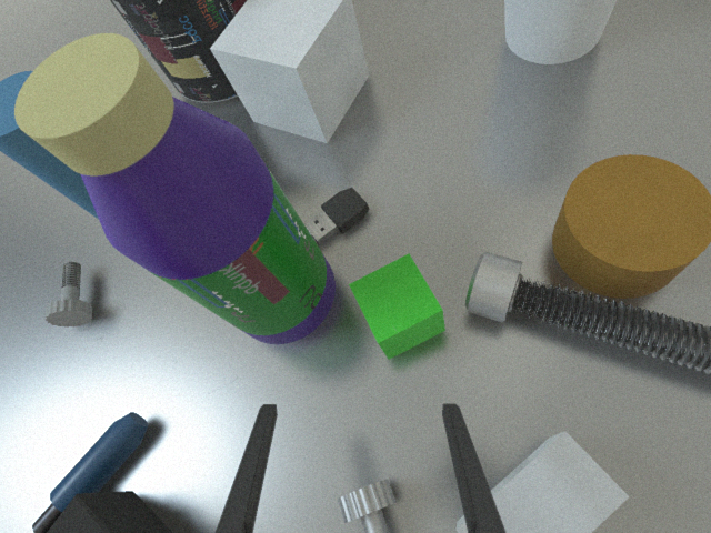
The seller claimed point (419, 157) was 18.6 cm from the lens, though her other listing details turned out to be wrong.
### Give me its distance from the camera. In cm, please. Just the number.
22.4

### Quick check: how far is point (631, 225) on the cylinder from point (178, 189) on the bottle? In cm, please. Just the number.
15

